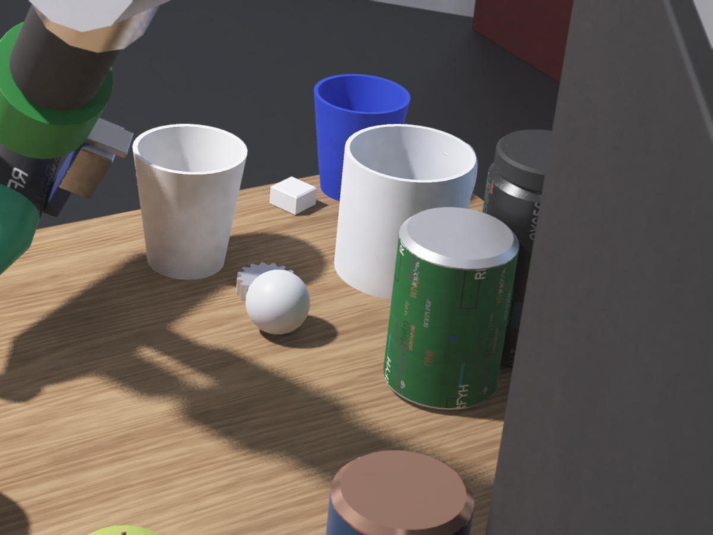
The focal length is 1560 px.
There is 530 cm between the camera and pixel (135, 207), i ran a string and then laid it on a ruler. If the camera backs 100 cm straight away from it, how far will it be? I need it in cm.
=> 630 cm
